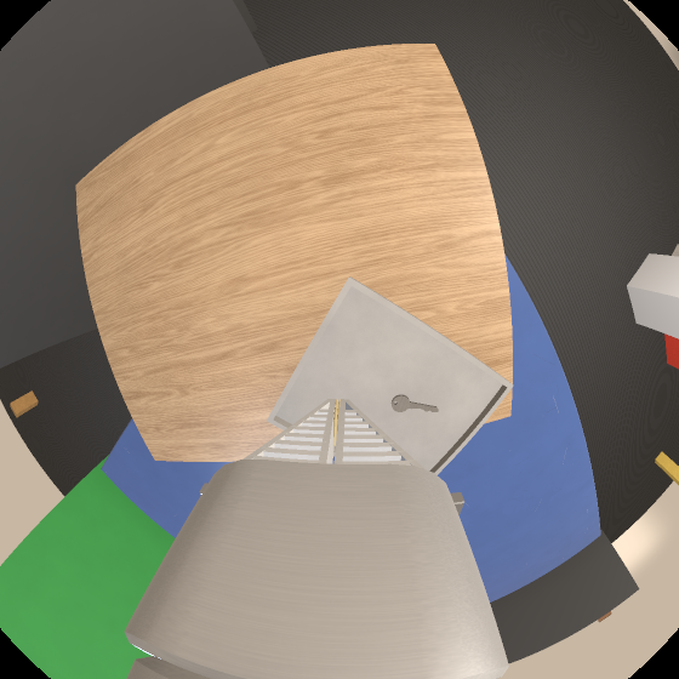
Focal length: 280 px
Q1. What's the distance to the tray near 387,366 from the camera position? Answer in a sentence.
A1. Seen from the camera, the tray near 387,366 lies at a depth of 265 mm.

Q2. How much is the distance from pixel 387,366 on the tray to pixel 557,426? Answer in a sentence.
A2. The vector from pixel 387,366 on the tray to pixel 557,426 has a length of 259 mm.

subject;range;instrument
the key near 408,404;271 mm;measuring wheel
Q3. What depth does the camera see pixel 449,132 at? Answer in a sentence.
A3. The range from the camera to pixel 449,132 is 200 mm.

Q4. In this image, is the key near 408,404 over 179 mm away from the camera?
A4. Yes

